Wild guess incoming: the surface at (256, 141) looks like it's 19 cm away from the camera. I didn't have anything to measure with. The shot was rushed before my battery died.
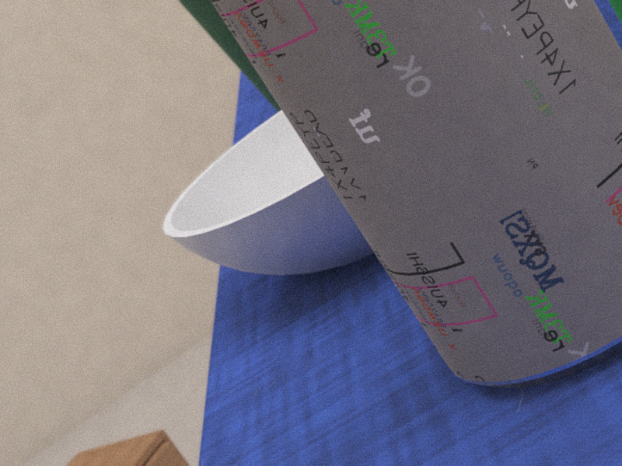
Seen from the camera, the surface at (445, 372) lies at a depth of 30.2 cm.
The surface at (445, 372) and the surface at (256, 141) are 18.7 cm apart.
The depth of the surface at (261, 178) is 46.6 cm.
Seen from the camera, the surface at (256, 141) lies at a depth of 47.1 cm.
